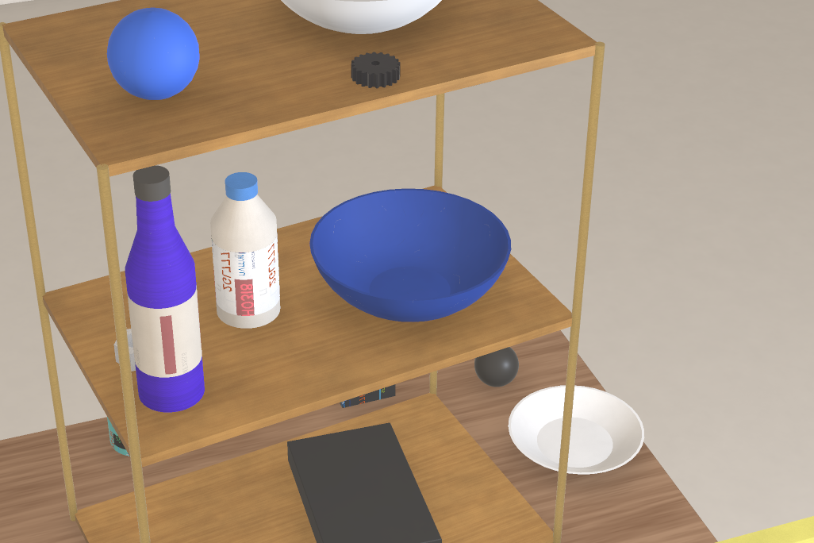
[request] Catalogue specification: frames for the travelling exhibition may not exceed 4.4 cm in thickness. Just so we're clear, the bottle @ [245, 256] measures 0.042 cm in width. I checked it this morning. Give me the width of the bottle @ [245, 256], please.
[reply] About 6 cm, going by the photo. Is 0.042 cm a typo?
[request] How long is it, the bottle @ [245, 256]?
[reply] 16 cm
